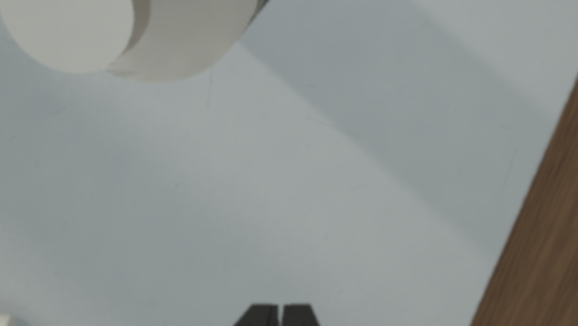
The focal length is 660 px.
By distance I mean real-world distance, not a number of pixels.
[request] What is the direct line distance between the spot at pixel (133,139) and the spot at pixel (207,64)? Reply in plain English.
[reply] Just about 16.3 cm.
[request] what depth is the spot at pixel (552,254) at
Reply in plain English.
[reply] The camera is 128.1 cm from the spot at pixel (552,254).
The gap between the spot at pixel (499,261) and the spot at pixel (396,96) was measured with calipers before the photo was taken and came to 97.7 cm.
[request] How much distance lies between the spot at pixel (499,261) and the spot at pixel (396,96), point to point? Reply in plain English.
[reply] I get 97.7 cm.
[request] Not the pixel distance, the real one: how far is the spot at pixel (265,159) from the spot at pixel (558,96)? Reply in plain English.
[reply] Straight line: 14.2 cm.
